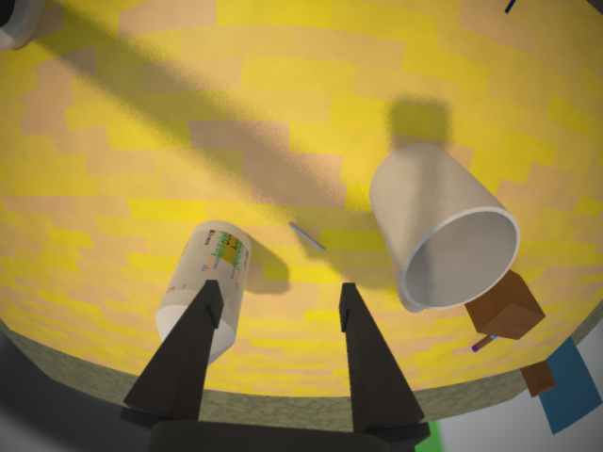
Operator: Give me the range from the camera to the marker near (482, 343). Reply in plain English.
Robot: The depth of the marker near (482, 343) is 0.391 meters.
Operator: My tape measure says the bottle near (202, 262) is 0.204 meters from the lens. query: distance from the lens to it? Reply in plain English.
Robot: In camera coordinates, the bottle near (202, 262) has a depth of 0.204 meters.
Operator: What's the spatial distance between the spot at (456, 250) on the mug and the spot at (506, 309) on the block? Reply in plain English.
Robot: A straight line from the spot at (456, 250) on the mug to the spot at (506, 309) on the block would be 0.1 meters long.
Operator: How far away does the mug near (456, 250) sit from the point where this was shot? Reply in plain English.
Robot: The z-distance from the camera to the mug near (456, 250) is 0.209 meters.
